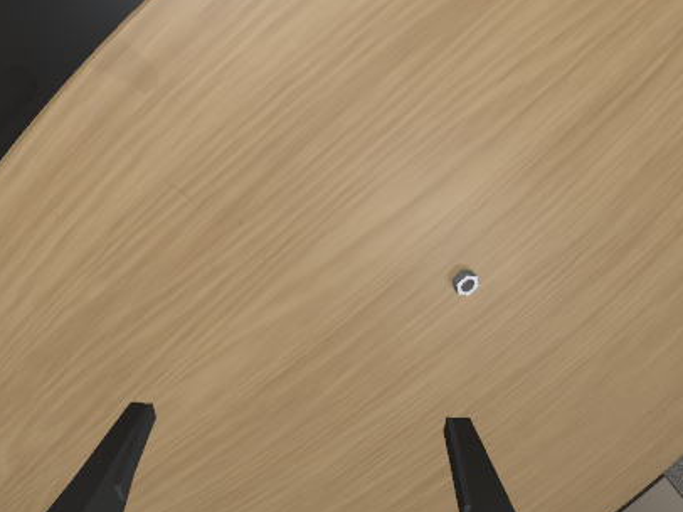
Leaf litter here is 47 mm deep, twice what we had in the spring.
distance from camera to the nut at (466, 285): 292 mm
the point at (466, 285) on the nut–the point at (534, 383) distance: 135 mm
